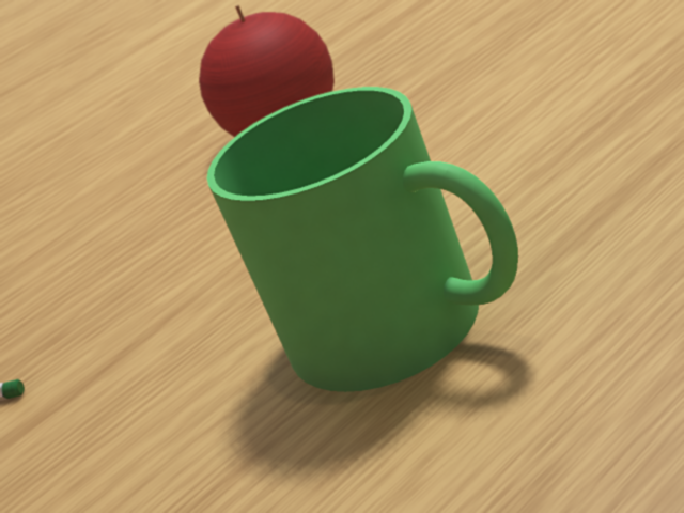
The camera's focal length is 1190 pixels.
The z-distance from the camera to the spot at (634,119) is 0.59 meters.
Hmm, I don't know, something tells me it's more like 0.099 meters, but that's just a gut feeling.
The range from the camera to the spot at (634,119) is 0.59 meters.
